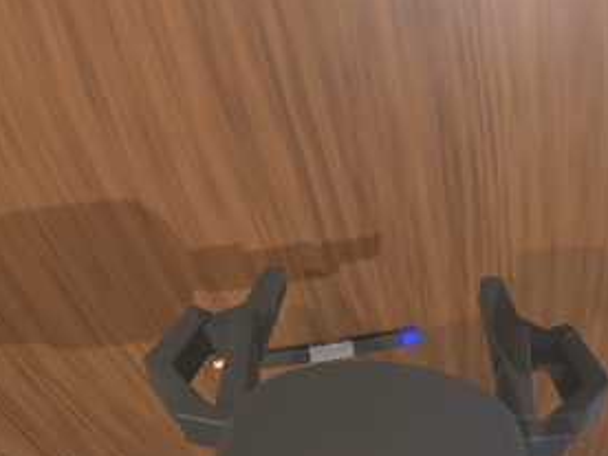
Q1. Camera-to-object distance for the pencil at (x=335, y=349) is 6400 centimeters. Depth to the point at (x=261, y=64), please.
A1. 14.6 centimeters.

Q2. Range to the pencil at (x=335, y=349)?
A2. About 21.6 centimeters, going by the photo. Is 6400 centimeters a typo?

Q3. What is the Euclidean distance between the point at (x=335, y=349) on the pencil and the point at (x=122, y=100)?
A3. 14 centimeters.

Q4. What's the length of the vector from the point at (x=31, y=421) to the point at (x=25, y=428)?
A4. 1.1 centimeters.

